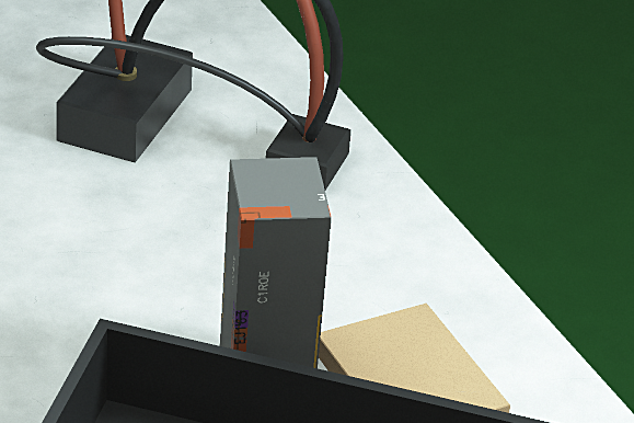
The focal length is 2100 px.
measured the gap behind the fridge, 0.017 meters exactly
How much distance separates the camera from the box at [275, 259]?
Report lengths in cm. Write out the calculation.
Actual span ≈ 15.2 cm
Edges: (271, 357), (282, 158)
Span in the image = √((282 - 271)² + (357 - 158)²) = 199 px
Distance from the camera = focal length × actual span / span in the image = 2100 × 15.2 / 199 = 160.4 cm
